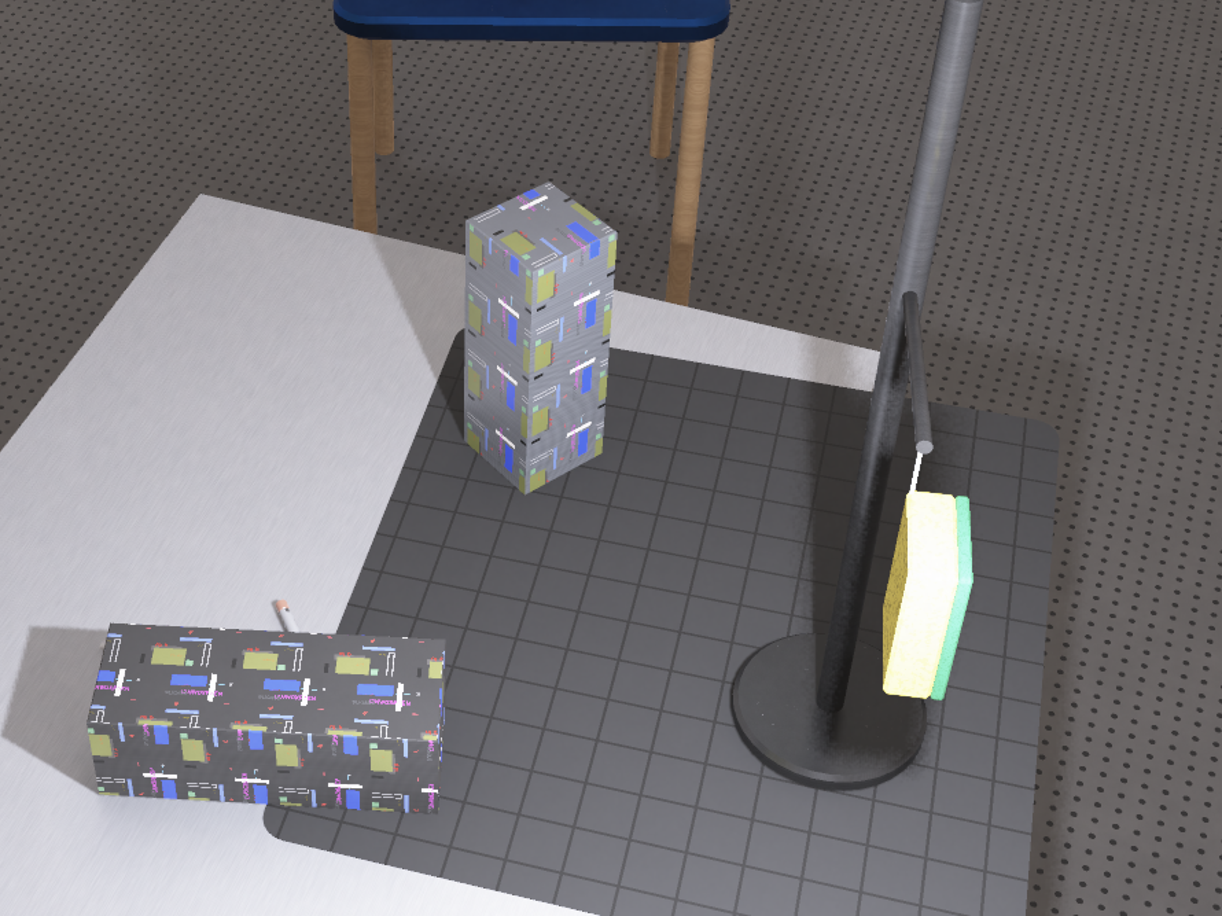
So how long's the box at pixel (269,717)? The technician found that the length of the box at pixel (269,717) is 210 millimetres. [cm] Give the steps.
Real span = 21.0 cm (from the question)
Answer: 21.0 cm
